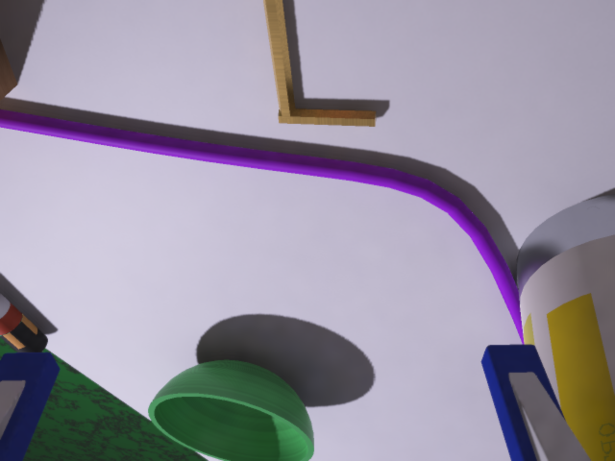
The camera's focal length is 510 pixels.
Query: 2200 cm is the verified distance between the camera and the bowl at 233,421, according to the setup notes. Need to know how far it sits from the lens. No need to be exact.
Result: About 28 cm, going by the photo. Is 2200 cm a typo?
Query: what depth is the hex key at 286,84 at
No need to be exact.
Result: 13 cm
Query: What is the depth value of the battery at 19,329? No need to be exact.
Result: 25 cm
